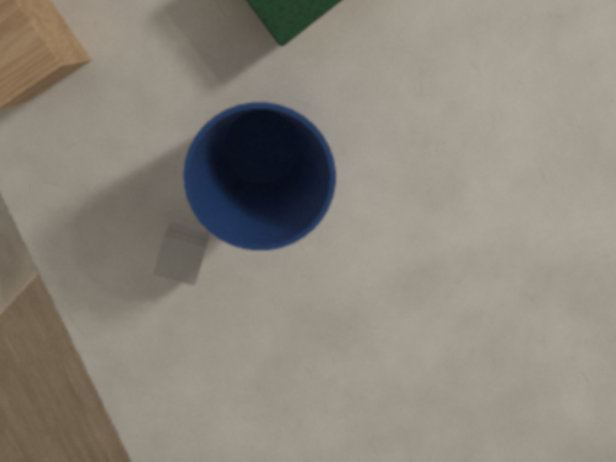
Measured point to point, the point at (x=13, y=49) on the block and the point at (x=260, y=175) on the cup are 15.7cm apart.
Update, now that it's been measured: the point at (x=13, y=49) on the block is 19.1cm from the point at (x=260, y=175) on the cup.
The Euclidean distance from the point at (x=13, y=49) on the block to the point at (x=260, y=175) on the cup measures 19.1cm.
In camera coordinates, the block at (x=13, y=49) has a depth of 39.3cm.
